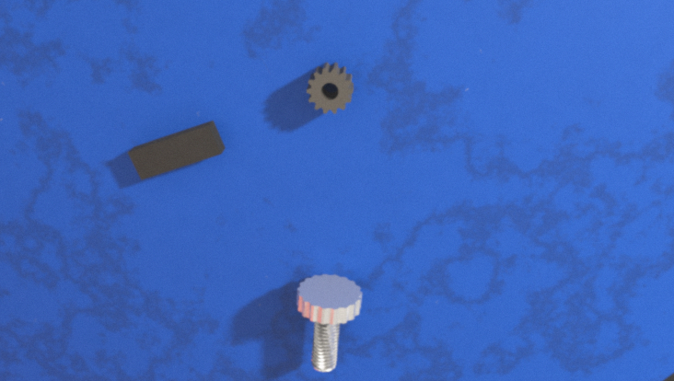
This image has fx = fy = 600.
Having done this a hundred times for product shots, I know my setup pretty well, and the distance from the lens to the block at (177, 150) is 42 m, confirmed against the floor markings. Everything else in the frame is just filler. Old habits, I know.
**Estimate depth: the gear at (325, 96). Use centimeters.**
About 39.8 centimeters from the camera.

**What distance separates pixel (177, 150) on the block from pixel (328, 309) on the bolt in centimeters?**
Around 15.3 centimeters, point to point.

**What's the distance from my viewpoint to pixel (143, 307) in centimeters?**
Somewhere near 48.7 centimeters.

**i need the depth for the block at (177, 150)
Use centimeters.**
That 42 m doesn't fit this picture. I'd estimate 41.9 centimeters.

